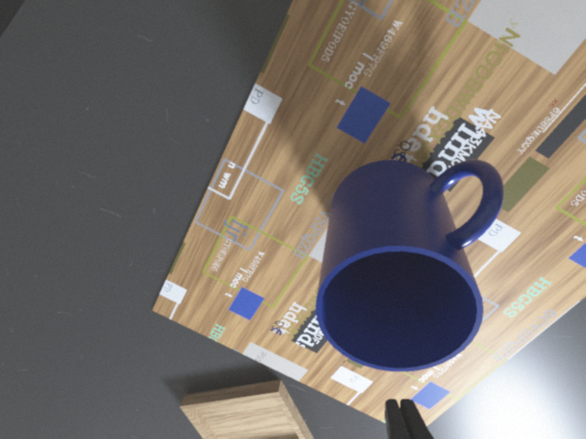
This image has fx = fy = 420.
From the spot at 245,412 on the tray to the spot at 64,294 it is 223 mm.
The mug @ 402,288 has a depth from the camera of 292 mm.
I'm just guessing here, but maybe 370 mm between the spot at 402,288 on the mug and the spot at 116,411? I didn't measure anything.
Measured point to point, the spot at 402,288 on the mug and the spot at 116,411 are 387 mm apart.
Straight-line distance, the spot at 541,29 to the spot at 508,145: 70 mm.
